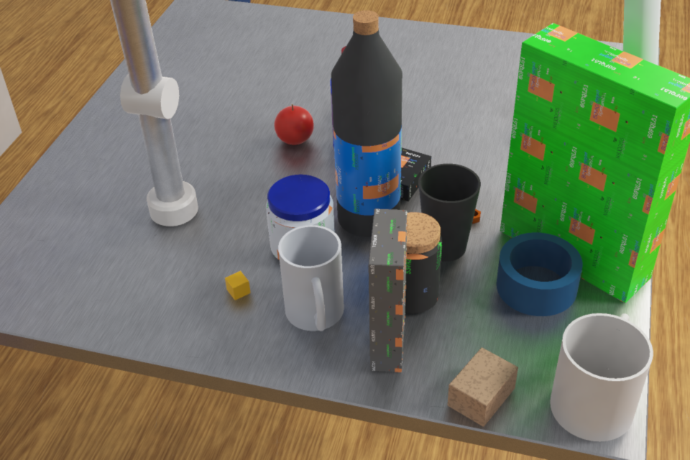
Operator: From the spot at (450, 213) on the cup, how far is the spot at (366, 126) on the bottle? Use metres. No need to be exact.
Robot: 0.15 m
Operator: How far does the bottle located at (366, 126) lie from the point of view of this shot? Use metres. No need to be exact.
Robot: 1.1 m
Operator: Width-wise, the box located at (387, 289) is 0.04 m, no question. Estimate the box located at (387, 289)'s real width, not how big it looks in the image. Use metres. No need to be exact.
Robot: 0.04 m
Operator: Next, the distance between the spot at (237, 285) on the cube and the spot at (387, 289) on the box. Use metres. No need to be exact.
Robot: 0.26 m
